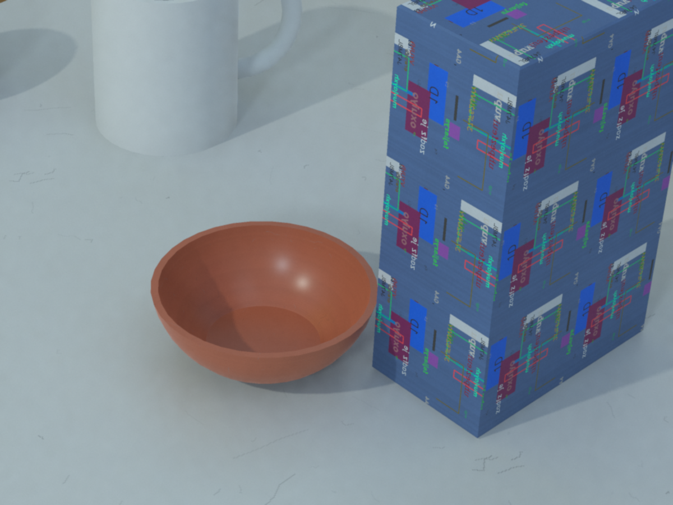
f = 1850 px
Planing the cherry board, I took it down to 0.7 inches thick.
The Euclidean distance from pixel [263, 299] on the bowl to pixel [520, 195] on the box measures 6.2 inches.
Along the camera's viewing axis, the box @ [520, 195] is 26.1 inches out.
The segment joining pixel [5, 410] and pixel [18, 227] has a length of 4.9 inches.
